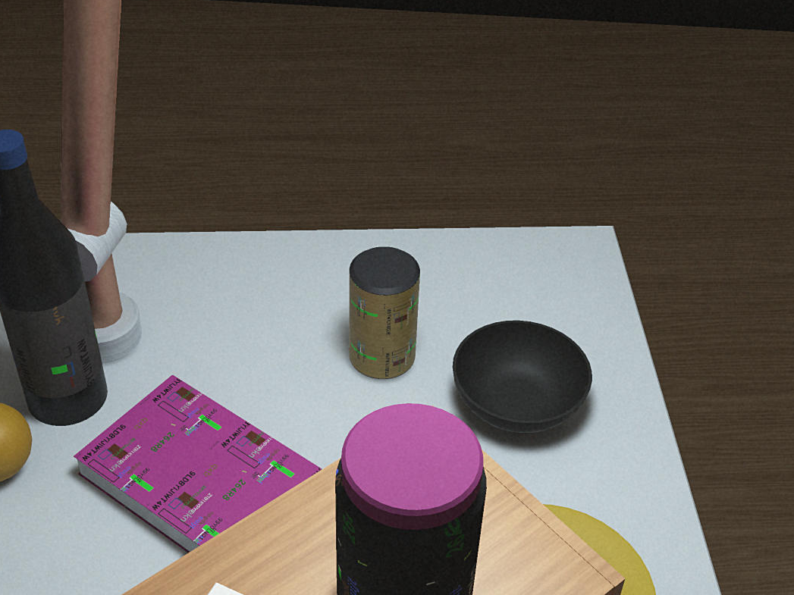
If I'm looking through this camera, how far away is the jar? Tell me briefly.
Depth: 54.5 centimetres.
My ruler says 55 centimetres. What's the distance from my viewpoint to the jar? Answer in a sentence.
The stated value is 55 centimetres.
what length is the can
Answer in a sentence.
It's 13.3 centimetres long.
